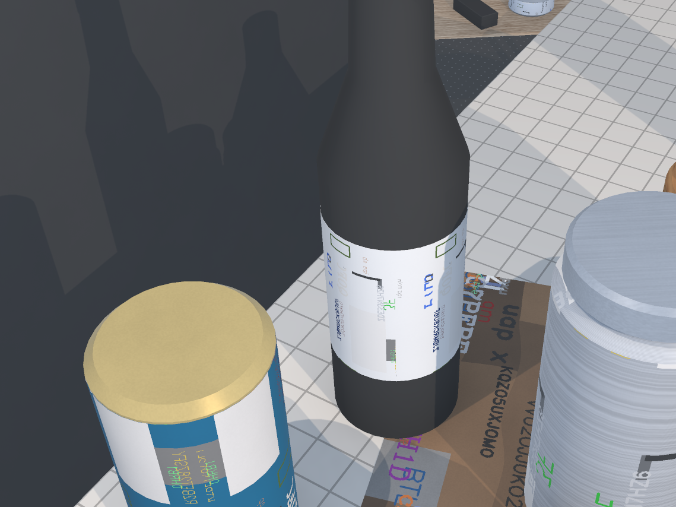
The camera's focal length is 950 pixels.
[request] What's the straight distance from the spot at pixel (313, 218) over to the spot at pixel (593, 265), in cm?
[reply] I'd say 70.7cm.
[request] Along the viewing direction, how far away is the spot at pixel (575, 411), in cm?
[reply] It's 33.3cm away.
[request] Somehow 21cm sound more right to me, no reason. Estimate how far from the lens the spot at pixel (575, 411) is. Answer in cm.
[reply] Looks like 33.3cm.
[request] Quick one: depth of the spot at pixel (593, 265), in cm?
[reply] Around 30.6cm.
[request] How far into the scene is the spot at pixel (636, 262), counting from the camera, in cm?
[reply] Roughly 30.5cm from the viewpoint.
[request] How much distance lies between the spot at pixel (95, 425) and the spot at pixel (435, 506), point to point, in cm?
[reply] Around 46.4cm, point to point.
